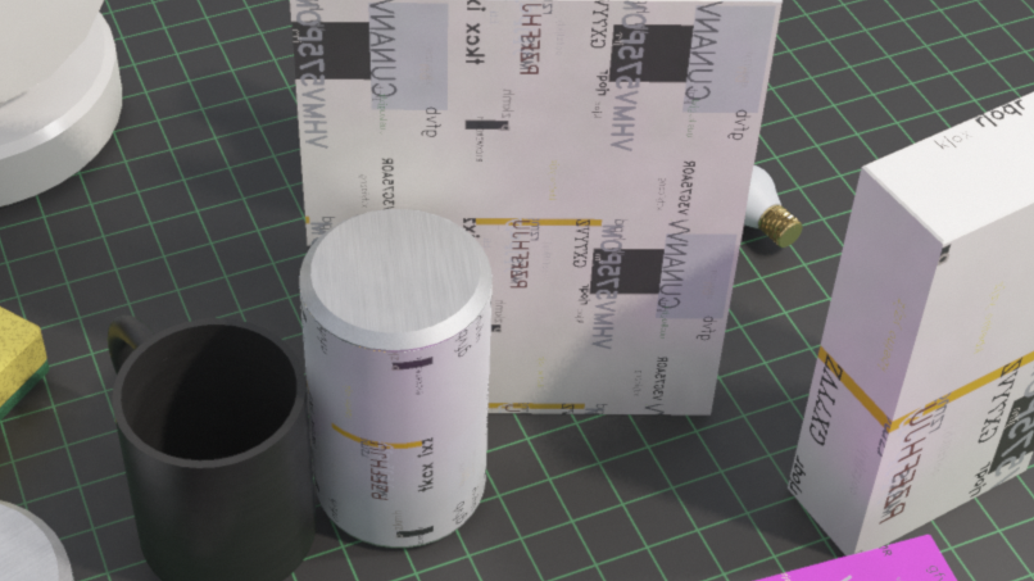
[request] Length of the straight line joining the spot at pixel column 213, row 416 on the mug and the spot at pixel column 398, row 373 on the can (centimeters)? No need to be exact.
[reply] 11
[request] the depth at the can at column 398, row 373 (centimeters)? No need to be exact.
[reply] 62
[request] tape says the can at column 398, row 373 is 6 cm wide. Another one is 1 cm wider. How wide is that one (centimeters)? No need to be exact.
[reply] 7
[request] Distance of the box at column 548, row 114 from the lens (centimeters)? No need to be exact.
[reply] 59
